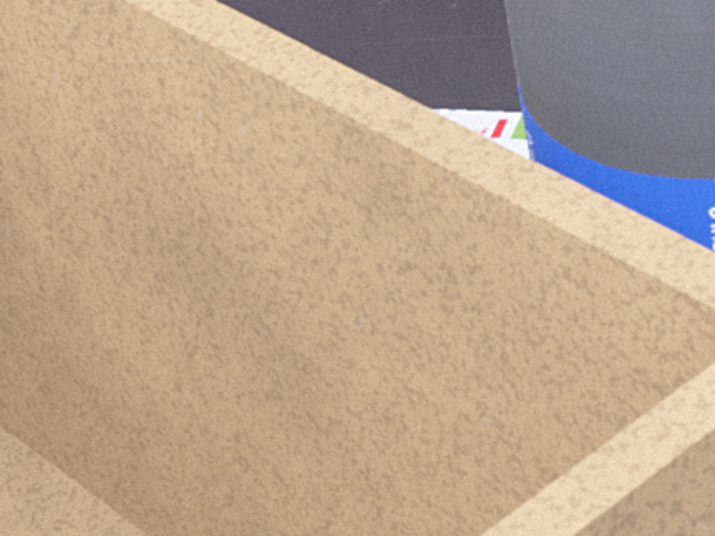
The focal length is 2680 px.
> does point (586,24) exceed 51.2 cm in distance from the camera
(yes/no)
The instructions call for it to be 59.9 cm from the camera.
no
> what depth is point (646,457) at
around 36.7 cm
